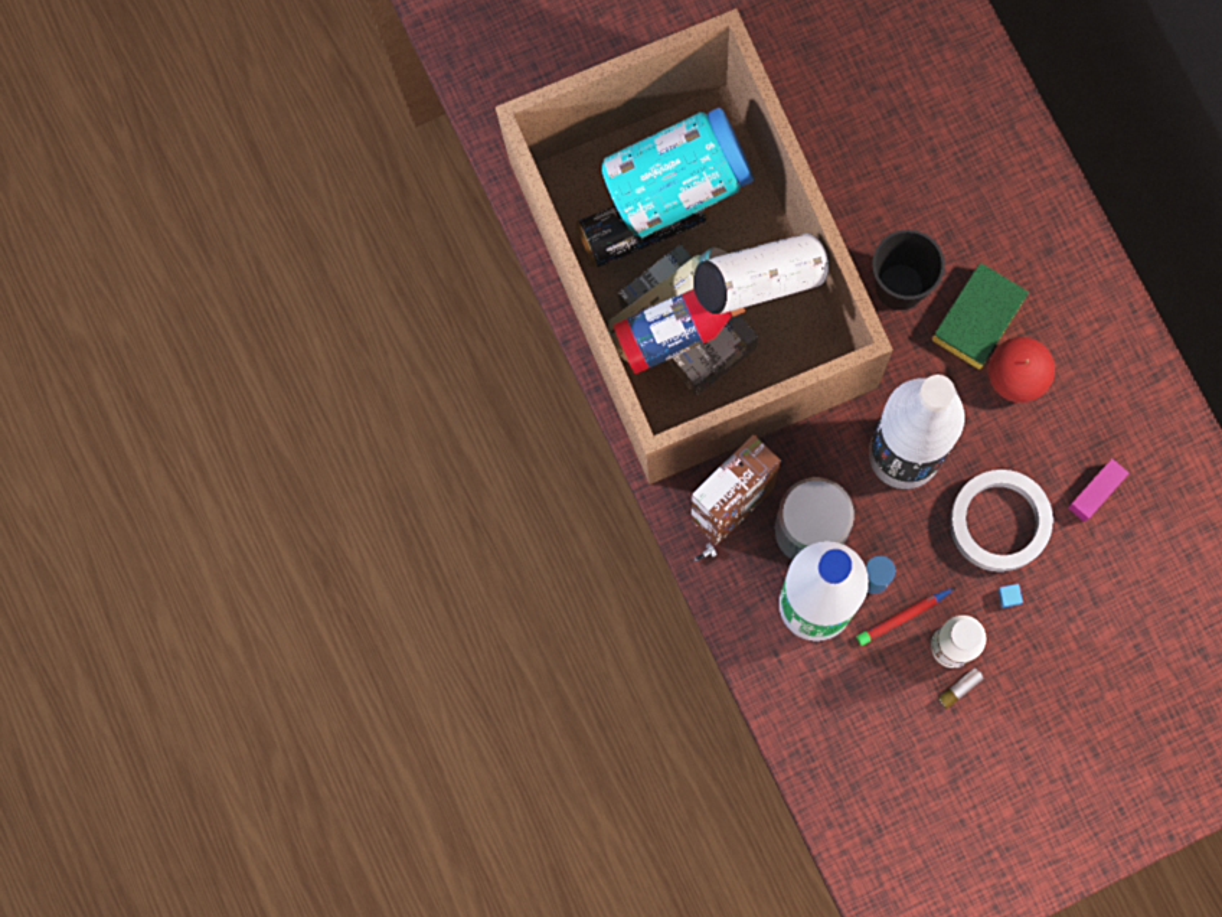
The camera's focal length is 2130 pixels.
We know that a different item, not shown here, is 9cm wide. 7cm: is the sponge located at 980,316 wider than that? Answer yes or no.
No
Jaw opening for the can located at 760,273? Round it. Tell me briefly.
Approximately 5cm.
